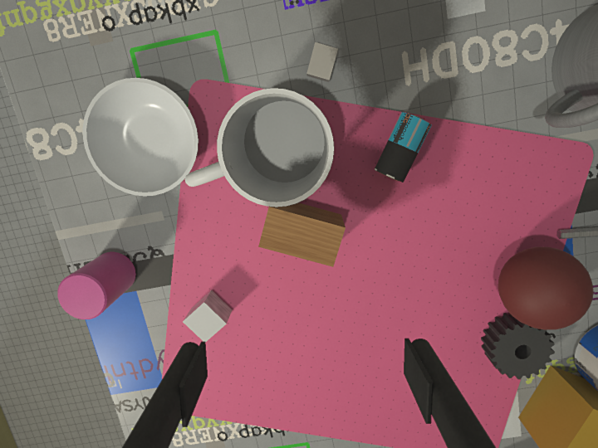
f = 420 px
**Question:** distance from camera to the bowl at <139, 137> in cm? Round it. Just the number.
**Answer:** 35

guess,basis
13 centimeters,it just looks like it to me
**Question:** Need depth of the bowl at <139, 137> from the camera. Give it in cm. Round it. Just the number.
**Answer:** 35

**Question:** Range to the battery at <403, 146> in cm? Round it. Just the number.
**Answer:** 33

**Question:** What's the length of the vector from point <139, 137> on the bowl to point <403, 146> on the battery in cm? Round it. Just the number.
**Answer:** 22

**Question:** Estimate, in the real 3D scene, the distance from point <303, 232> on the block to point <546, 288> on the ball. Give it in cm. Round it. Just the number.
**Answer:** 18

